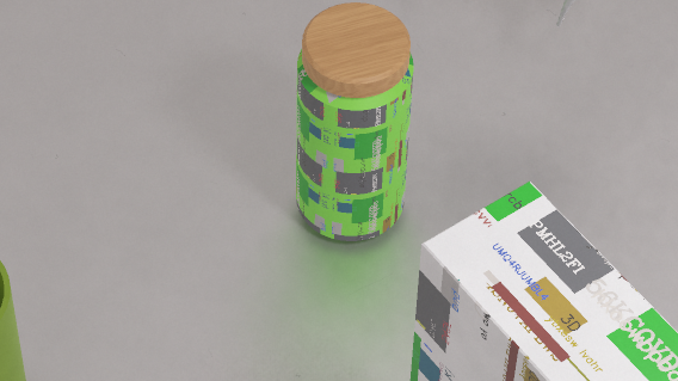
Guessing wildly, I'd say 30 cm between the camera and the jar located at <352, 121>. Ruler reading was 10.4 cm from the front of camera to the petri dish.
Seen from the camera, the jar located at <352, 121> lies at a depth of 114 cm.
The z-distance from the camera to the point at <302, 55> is 113.7 cm.
